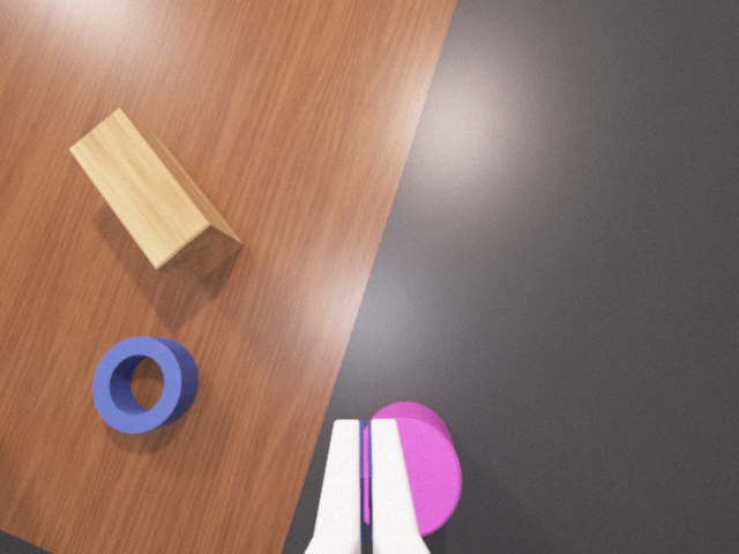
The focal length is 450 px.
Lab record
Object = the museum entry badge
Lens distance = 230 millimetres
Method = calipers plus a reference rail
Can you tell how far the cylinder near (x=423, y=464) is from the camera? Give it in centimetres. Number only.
18.5

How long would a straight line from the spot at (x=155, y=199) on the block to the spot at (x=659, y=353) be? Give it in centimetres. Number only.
27.3

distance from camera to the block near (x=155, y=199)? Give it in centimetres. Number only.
23.1

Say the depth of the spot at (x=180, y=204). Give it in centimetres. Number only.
22.9

